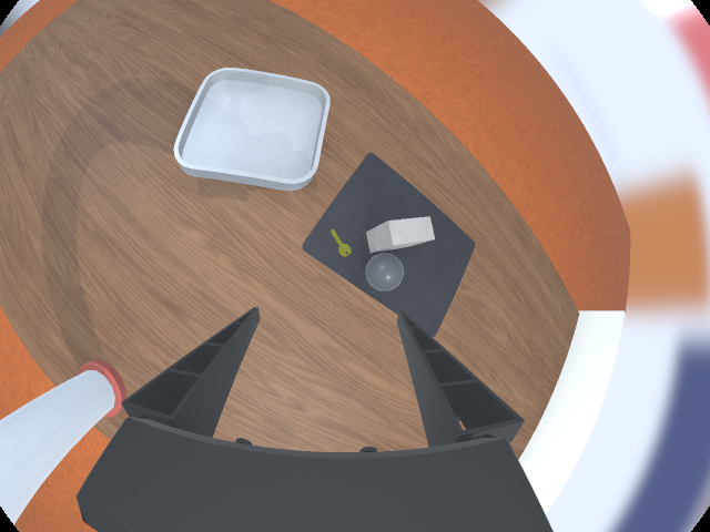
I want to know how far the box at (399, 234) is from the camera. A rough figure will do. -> 35 centimeters
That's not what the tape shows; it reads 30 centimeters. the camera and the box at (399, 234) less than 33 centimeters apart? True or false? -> true
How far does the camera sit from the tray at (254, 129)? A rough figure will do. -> 31 centimeters
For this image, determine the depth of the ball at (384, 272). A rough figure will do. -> 31 centimeters
